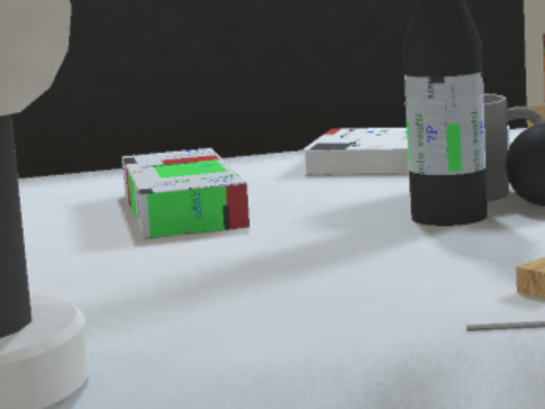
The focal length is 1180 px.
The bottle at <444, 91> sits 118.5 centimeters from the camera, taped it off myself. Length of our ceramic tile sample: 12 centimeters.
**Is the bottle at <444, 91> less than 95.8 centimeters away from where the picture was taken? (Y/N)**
N

